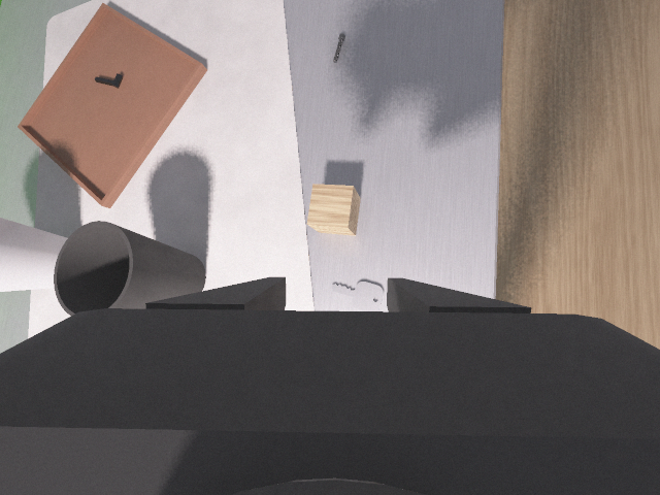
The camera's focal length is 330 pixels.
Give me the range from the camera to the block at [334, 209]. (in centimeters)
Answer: It's about 27.8 centimeters away.
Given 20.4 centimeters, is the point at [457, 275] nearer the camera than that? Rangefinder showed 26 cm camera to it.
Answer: No
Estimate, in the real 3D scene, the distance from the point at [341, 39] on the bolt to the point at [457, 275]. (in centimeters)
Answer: It comes to 24.2 centimeters.
